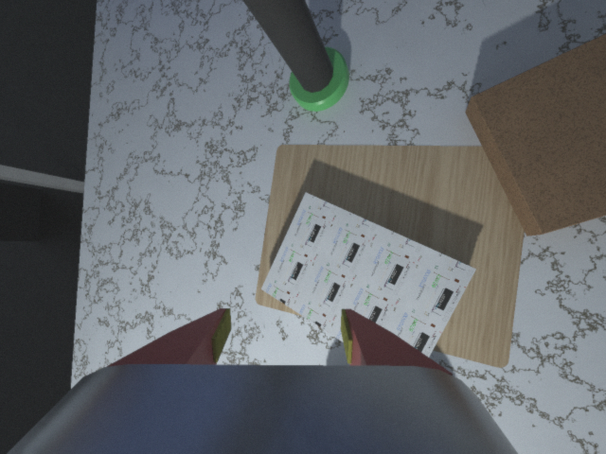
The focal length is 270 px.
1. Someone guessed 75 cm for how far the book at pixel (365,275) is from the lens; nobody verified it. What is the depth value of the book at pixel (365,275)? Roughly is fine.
~35 cm.
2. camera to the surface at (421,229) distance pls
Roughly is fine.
~35 cm.
